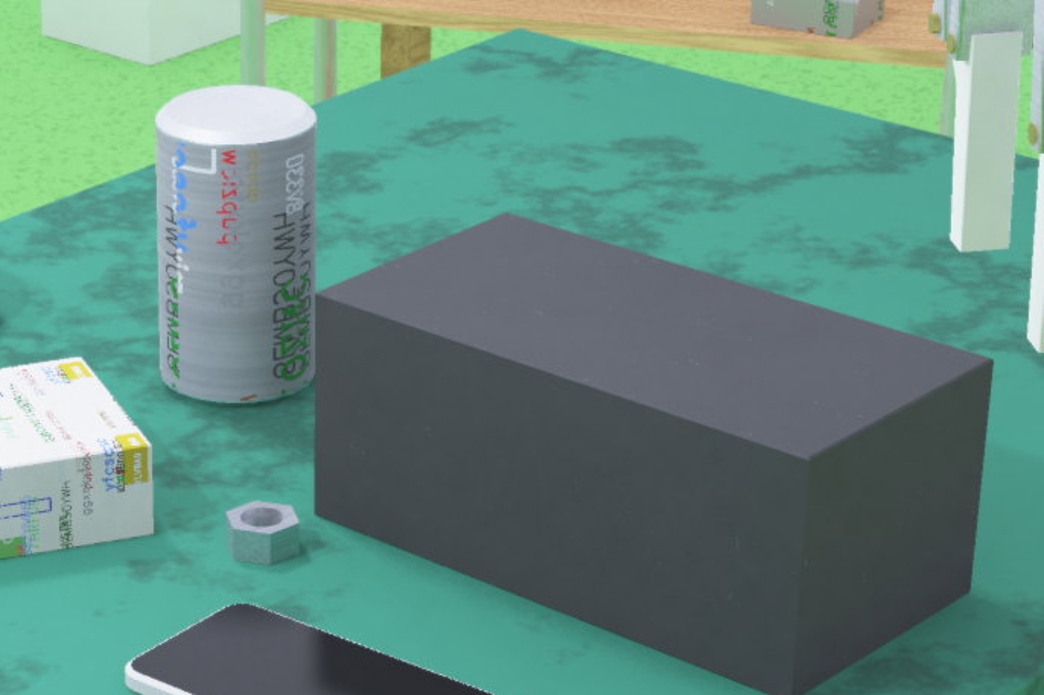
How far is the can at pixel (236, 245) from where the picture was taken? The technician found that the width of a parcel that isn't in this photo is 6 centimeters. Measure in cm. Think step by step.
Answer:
Real span: about 6.4 cm
Edges: (159, 246), (314, 246)
Span in the image = 314 - 159 = 155 px
Focal length: about 3320 px
Distance = focal length * real span / span in the image = 3320 * 6.4 / 155 = 137.1 cm
